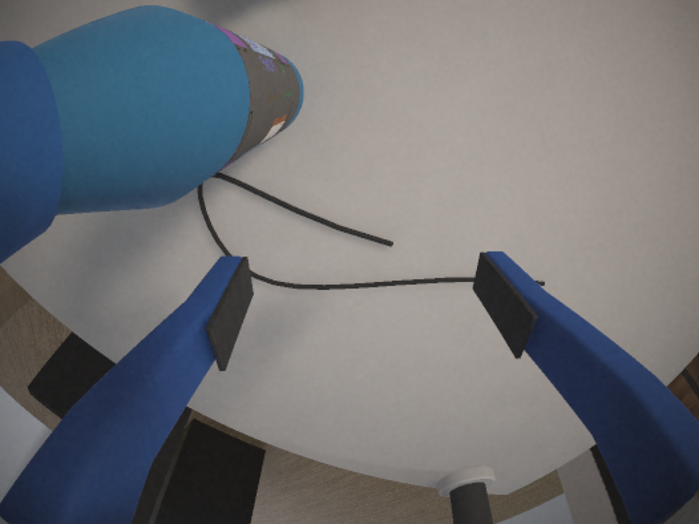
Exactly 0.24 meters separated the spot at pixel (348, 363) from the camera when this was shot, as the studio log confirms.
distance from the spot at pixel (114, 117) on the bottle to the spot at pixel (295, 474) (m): 2.2
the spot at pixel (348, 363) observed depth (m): 0.24
